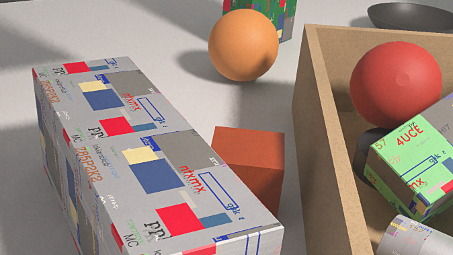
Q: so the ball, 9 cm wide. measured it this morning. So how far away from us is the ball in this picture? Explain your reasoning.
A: True size ~ 9.0 cm (given)
Edges: (208, 45), (278, 45)
Size in the image = 278 - 208 = 70 px
Focal length ~ 550 px
Depth = focal length * true size / size in the image = 550 * 9.0 / 70 = 70.7 cm
